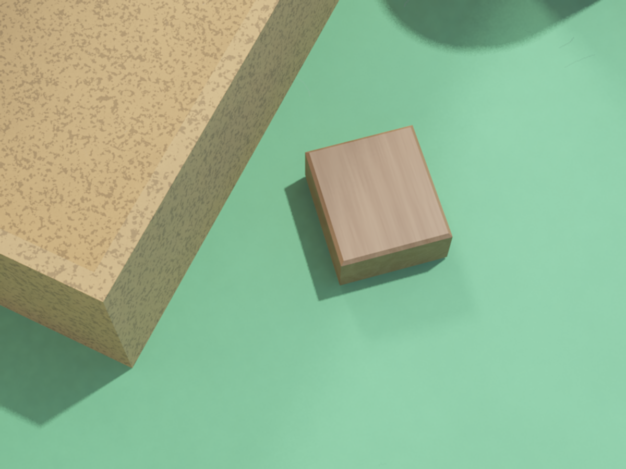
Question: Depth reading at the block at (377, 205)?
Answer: 47.7 cm

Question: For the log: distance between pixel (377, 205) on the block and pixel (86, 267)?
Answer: 11.7 cm

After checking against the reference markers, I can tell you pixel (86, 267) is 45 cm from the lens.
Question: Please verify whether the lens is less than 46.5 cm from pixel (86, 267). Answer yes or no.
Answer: yes

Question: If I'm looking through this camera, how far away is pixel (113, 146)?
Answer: 46.9 cm

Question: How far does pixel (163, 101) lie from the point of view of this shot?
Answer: 47.7 cm

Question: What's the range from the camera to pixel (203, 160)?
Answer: 41.3 cm

